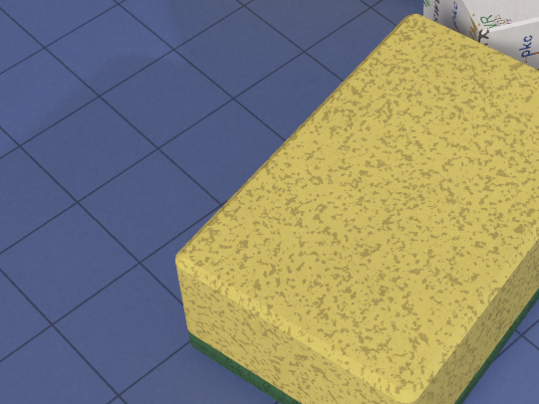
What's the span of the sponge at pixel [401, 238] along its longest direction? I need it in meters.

0.111 meters.

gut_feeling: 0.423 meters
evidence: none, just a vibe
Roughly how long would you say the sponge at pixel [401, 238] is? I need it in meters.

0.111 meters.

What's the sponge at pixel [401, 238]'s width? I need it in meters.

0.078 meters.

